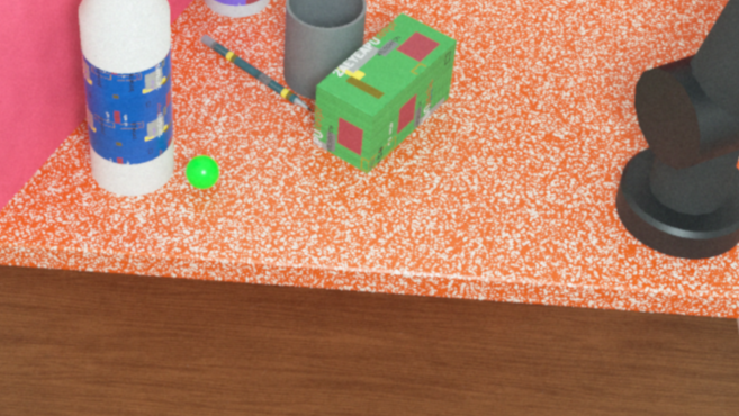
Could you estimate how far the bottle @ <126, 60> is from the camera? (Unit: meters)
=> 1.29 m.
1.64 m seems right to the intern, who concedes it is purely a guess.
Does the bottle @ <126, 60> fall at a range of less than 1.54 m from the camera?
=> Yes.
